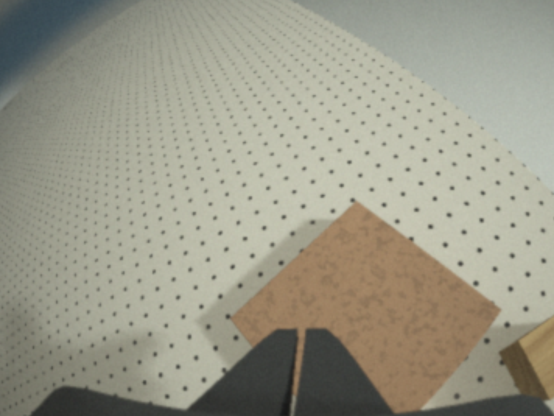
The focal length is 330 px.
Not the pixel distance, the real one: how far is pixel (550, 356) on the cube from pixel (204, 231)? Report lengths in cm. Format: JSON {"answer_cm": 23.8}
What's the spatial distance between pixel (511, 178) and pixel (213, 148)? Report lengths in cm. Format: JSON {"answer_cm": 25.4}
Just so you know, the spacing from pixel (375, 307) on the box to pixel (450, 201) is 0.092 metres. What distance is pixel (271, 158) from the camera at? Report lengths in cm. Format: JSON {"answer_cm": 25.9}
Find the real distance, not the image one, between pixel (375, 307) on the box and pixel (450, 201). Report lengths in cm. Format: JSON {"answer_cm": 9.2}
